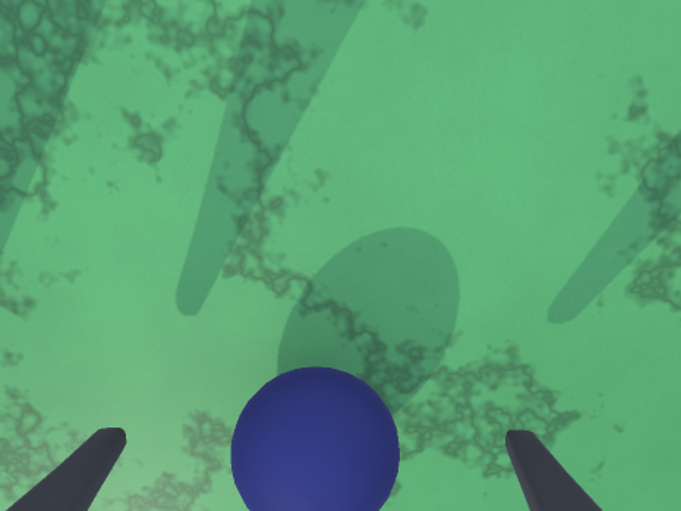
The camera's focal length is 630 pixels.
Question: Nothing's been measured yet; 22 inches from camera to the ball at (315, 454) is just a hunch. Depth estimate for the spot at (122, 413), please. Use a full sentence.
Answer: In camera coordinates, the spot at (122, 413) has a depth of 7.2 inches.

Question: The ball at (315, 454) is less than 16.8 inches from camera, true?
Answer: yep

